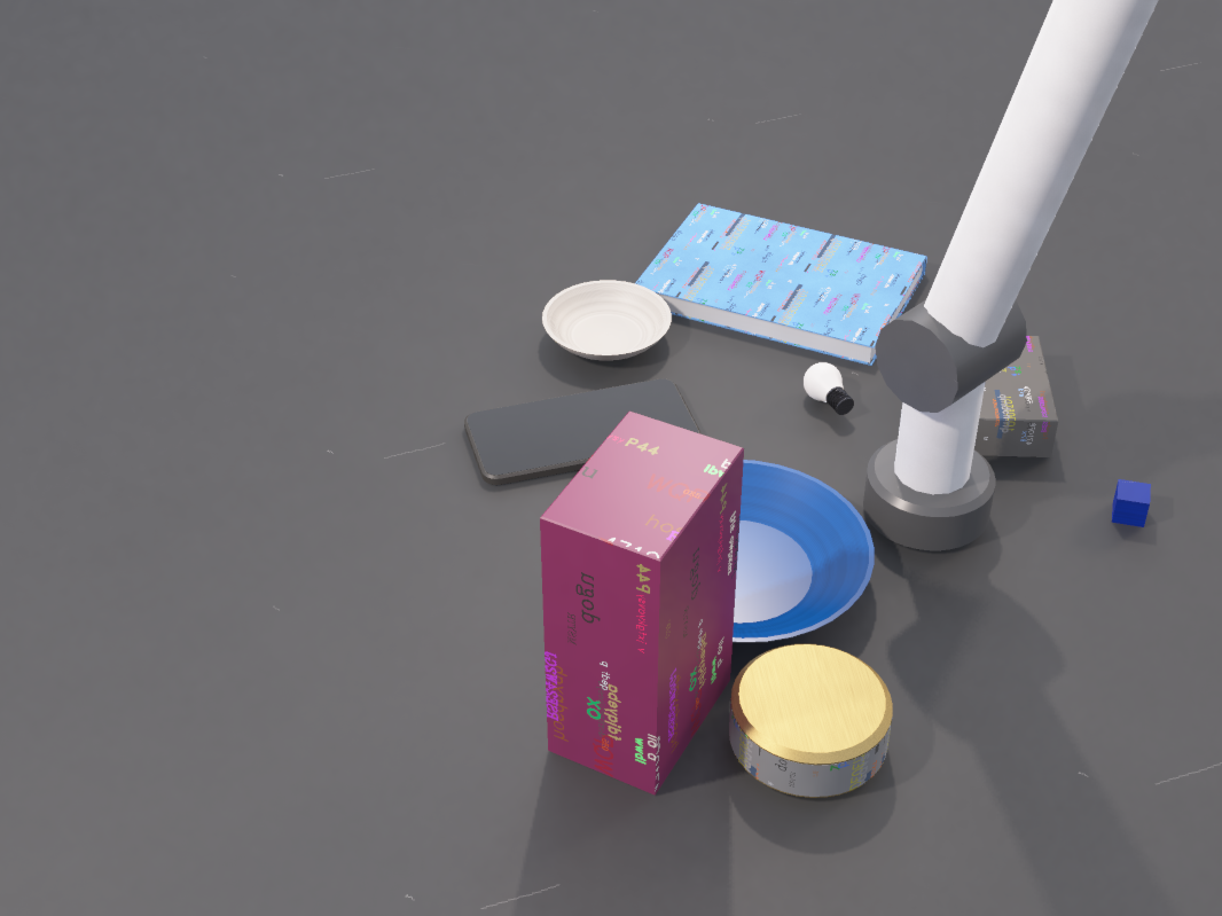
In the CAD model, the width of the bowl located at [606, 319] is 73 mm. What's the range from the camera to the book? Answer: The camera is 1049 mm from the book.
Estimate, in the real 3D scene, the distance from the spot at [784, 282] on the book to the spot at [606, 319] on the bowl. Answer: Straight line: 108 mm.
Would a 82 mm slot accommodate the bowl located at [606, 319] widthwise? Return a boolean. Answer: True
